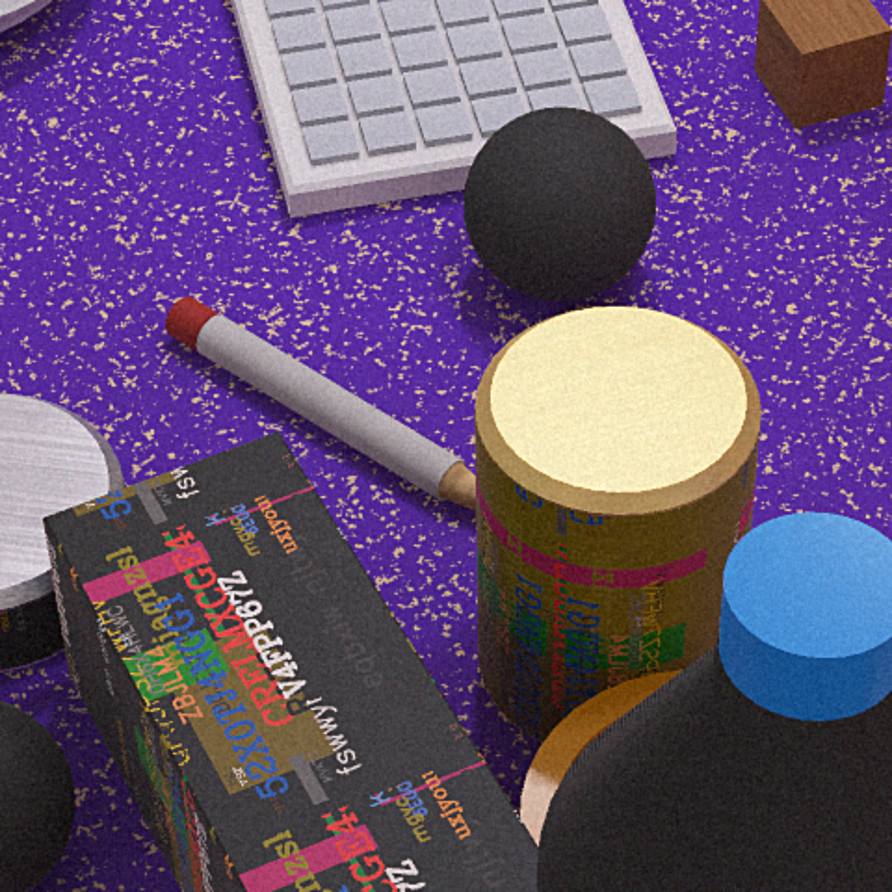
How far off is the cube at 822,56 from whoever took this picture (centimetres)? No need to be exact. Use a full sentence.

The camera sees the cube at 822,56 at a depth of 100 centimeters.

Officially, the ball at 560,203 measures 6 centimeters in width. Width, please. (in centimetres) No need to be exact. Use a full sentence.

The width of the ball at 560,203 is 6 centimeters.

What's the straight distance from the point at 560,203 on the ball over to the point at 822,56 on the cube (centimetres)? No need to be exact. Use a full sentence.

In the real scene, the point at 560,203 on the ball and the point at 822,56 on the cube are separated by 13 centimeters, point to point.

